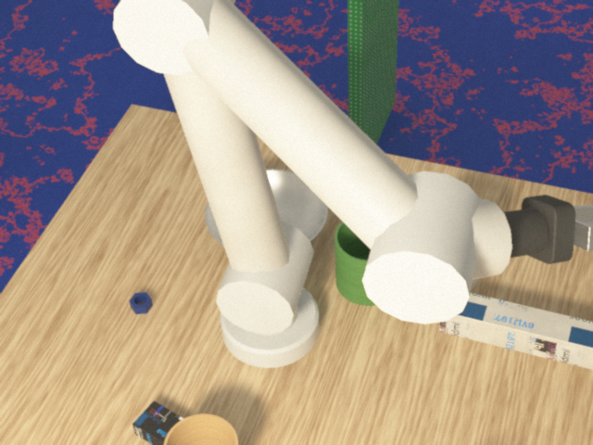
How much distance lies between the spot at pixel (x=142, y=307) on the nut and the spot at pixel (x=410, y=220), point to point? 54.8 centimetres
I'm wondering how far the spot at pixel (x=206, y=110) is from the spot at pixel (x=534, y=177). 195.8 centimetres
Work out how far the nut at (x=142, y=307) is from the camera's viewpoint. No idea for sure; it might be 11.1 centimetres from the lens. 136.7 centimetres
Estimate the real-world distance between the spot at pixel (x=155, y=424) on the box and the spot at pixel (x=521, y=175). 186 centimetres
